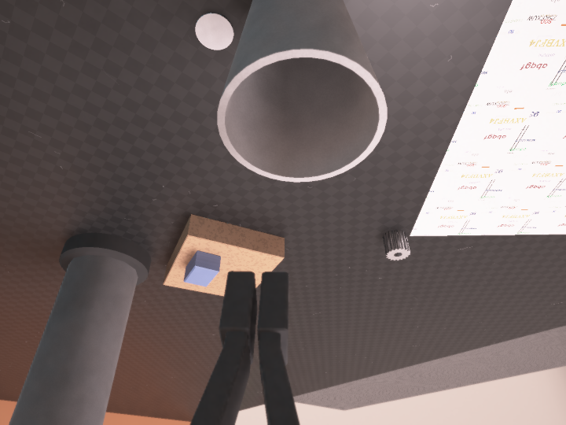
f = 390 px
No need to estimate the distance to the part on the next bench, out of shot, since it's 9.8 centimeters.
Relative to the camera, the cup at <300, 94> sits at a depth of 21 centimeters.
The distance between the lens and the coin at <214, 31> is 22 centimeters.
